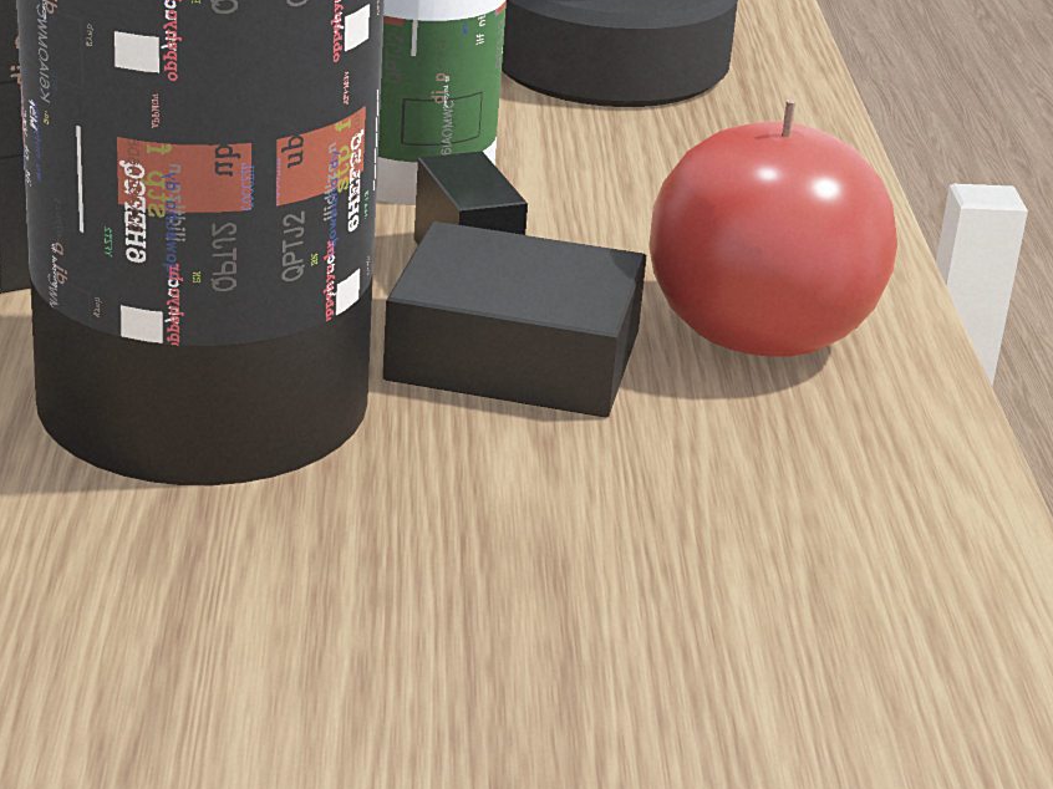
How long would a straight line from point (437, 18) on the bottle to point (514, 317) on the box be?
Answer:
12.7 cm
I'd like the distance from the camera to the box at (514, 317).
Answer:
55.9 cm
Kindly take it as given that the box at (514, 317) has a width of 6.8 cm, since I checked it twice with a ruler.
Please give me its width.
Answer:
6.8 cm
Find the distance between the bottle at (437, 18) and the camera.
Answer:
65 cm
